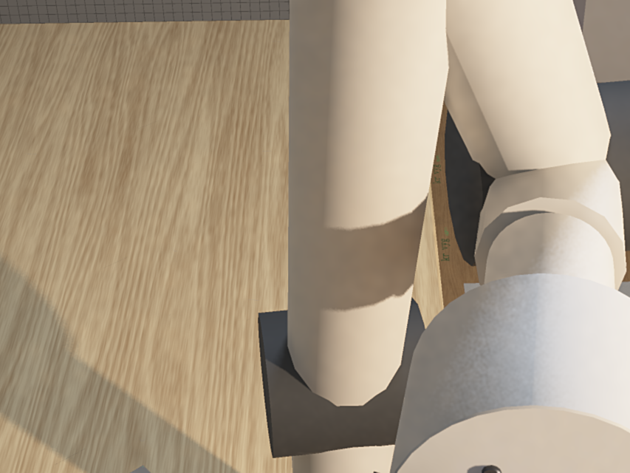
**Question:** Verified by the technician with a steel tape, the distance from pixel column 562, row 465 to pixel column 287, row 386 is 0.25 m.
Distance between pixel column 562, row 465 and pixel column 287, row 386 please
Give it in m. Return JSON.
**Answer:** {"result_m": 0.25}

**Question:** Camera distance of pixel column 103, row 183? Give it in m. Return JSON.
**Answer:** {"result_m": 0.994}

